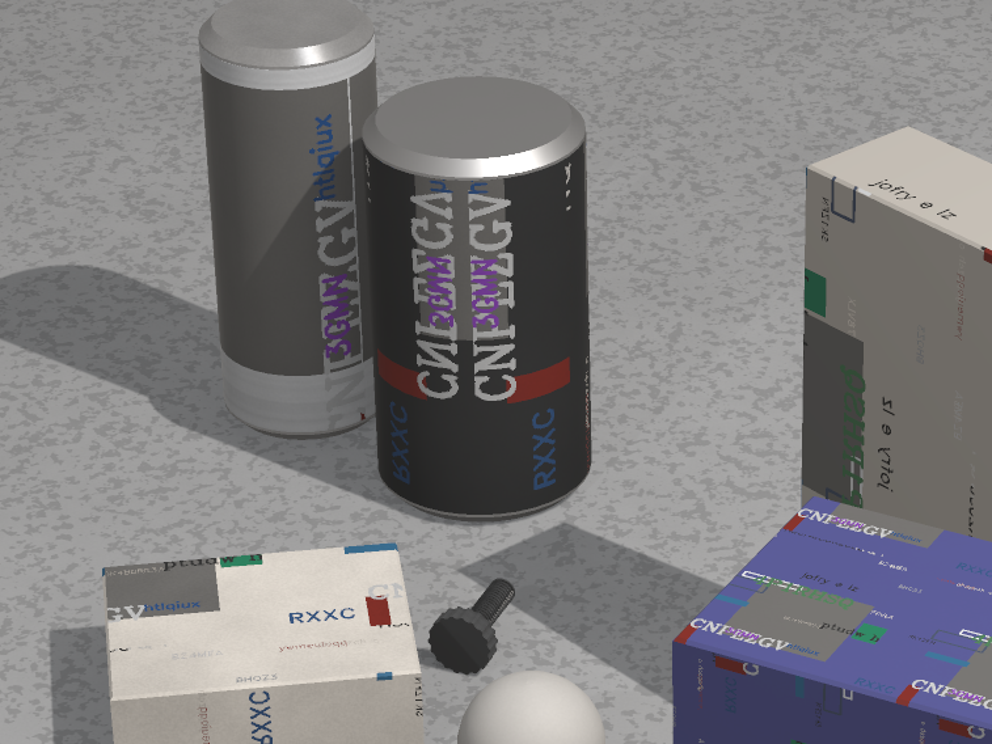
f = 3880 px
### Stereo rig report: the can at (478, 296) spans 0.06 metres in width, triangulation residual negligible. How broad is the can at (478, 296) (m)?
Using the given value, 0.06 metres.

